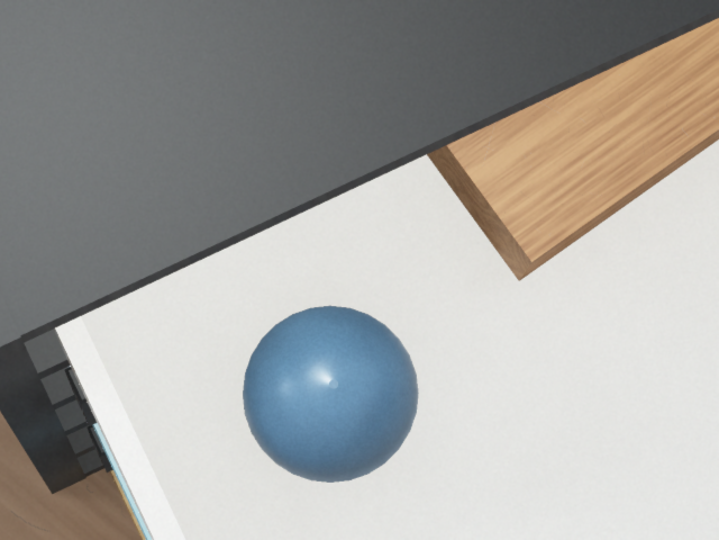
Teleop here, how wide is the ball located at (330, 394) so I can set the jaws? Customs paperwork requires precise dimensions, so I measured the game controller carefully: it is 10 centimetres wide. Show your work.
Depth ~ 92.9 cm
Edges: (268, 331), (391, 455)
Size in pixels = sqrt((391 - 268)**2 + (455 - 331)**2) = 175 px
Focal length ~ 3190 px
Real size = depth * size in pixels / focal length = 92.9 * 175 / 3190 = 5.1 cm
